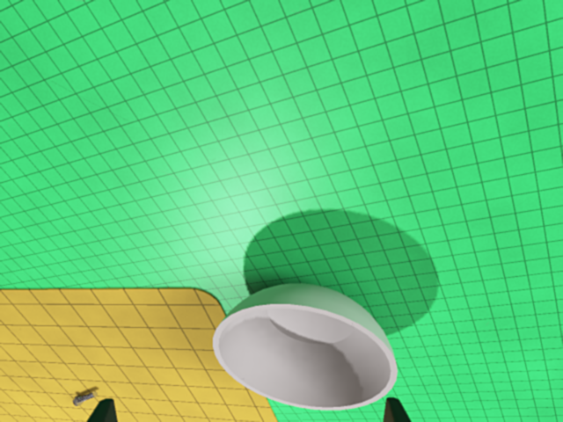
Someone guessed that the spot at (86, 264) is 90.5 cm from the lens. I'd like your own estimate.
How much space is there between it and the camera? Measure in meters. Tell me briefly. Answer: Roughly 0.286 m from the viewpoint.
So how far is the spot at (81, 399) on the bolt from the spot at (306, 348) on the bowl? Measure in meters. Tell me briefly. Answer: ~0.206 m
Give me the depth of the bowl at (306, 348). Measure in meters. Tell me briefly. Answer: Maybe 0.289 m.
